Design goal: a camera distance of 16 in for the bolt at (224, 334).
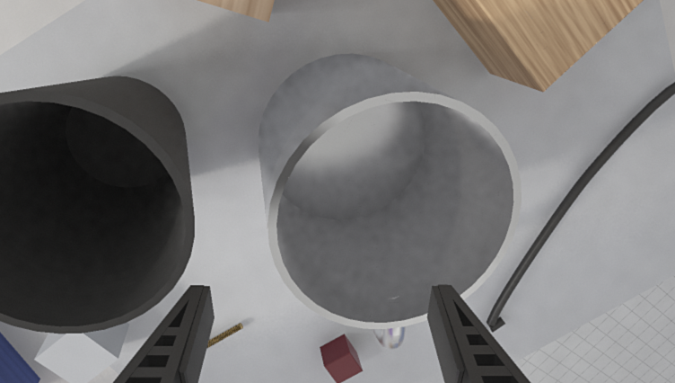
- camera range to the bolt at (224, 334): 11 in
